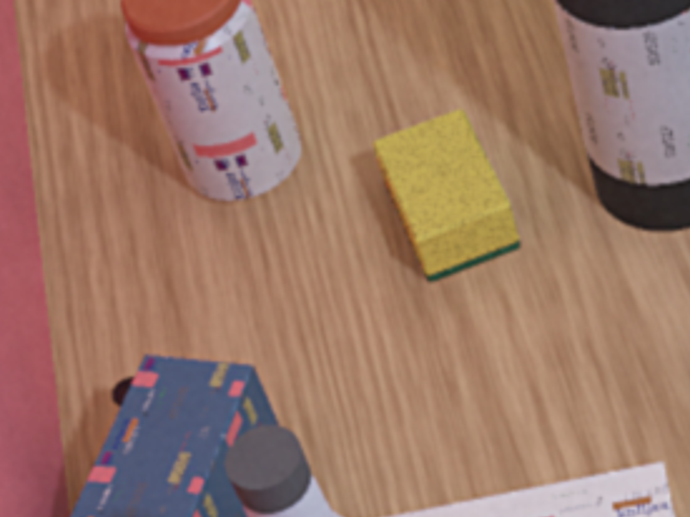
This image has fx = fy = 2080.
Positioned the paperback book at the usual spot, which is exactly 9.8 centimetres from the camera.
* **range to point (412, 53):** 128.7 centimetres
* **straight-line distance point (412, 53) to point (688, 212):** 23.7 centimetres
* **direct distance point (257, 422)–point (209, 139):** 20.4 centimetres
